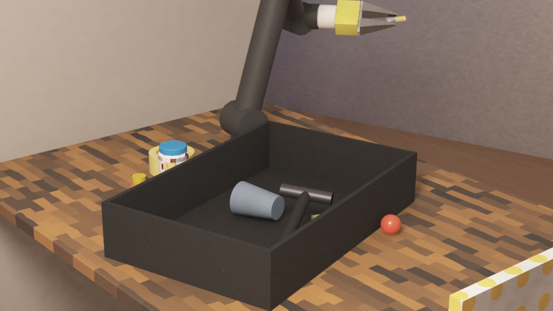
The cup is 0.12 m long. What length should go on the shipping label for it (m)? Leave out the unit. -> 0.12
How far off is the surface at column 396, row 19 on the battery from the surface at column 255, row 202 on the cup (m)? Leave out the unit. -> 0.78
